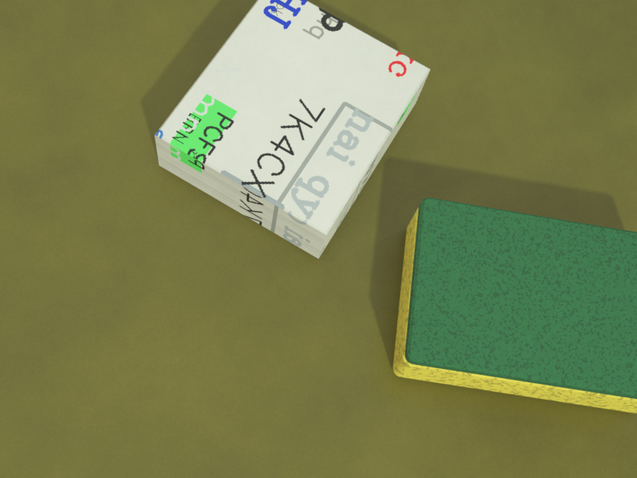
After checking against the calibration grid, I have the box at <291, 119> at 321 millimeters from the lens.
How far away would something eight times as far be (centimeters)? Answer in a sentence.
It works out to 256.8 cm.
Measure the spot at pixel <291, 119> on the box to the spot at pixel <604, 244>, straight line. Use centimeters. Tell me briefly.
12.6 cm
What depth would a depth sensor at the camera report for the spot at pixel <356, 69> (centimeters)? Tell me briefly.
Depth: 33.2 cm.
